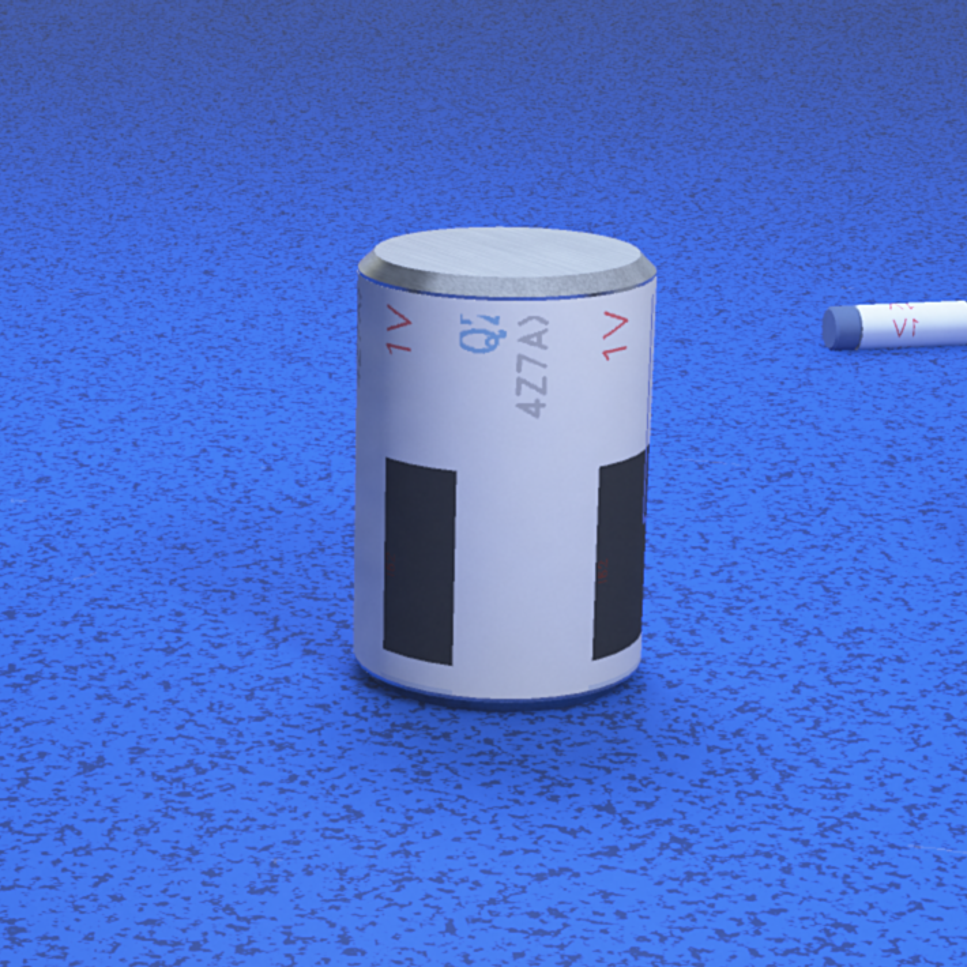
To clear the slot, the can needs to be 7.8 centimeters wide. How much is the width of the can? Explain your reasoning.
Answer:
Depth ≈ 70.7 cm
Opposite edges: (356, 467), (647, 471)
Span in pixels = √((647 - 356)² + (471 - 467)²) = 291 px
Focal length ≈ 2840 px
True span = depth × span in pixels / focal length = 70.7 × 291 / 2840 = 7.2 cm
